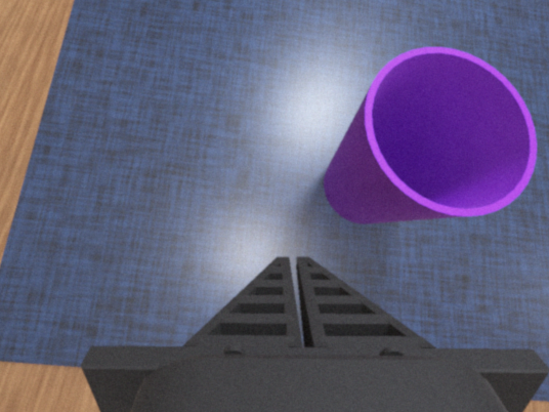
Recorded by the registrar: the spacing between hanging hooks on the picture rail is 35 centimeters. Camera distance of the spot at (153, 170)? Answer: Estimated at 20 centimeters.
